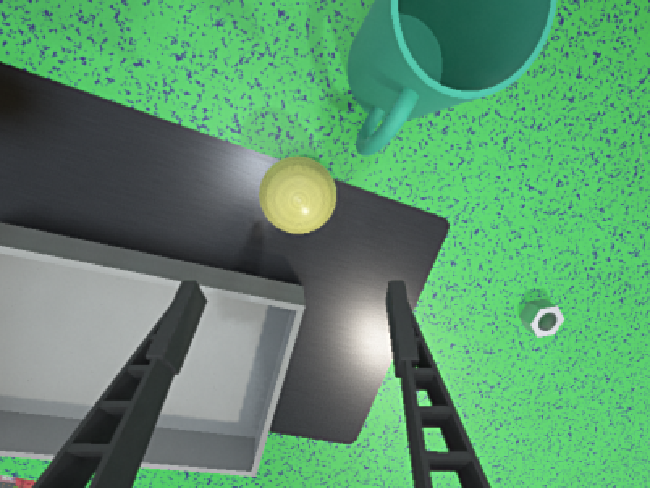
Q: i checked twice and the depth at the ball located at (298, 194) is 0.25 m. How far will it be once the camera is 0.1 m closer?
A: Going by the figure you gave, it's 0.15 m.
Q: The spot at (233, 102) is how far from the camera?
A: The camera is 0.292 m from the spot at (233, 102).
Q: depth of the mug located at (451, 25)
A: That's 0.26 m.
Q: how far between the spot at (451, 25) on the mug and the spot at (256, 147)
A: It comes to 0.21 m.
